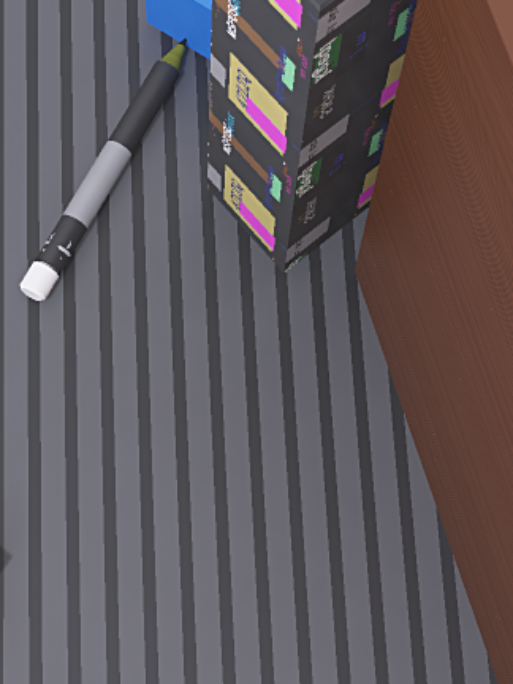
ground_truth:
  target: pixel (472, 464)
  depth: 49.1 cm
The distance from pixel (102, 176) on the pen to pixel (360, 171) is 8.4 cm.
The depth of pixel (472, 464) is 49.1 cm.
